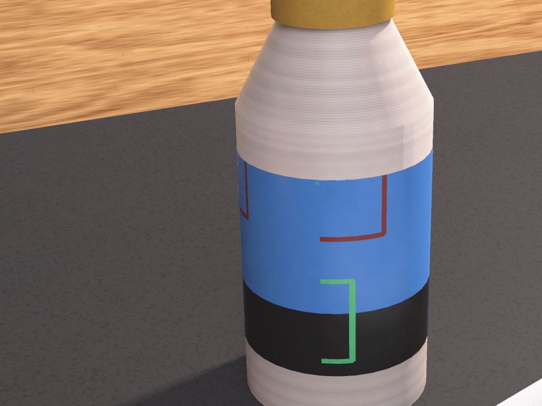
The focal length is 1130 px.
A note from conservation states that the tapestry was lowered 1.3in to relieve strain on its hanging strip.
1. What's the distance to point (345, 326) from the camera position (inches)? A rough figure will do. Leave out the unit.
11
